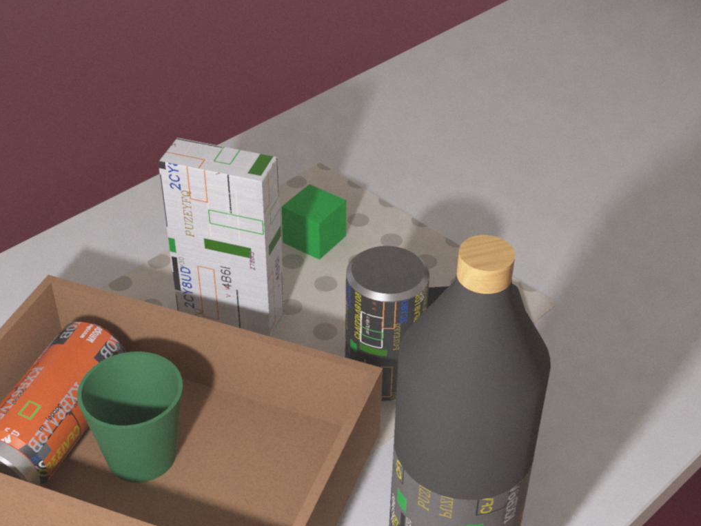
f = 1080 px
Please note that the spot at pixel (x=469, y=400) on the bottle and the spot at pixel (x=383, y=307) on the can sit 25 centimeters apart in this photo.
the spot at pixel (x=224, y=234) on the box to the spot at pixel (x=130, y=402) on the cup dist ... 16 centimeters
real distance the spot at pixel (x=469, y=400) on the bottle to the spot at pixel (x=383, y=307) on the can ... 25 centimeters
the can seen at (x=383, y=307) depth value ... 84 centimeters
